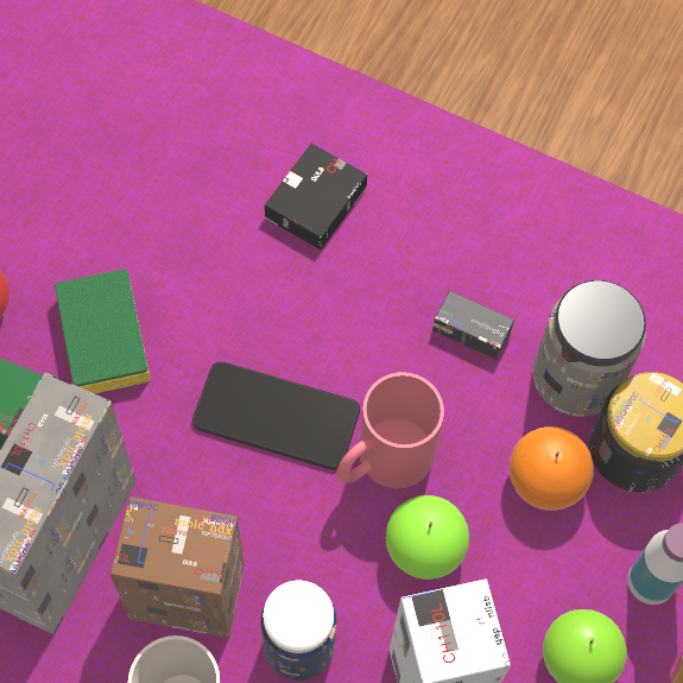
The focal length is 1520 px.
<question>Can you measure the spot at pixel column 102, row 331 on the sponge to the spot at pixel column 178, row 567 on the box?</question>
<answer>Taking depth into account, the spot at pixel column 102, row 331 on the sponge and the spot at pixel column 178, row 567 on the box are 1 ft apart.</answer>
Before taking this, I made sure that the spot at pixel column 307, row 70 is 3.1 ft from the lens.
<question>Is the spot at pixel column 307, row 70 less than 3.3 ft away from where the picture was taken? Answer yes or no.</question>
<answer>Yes.</answer>
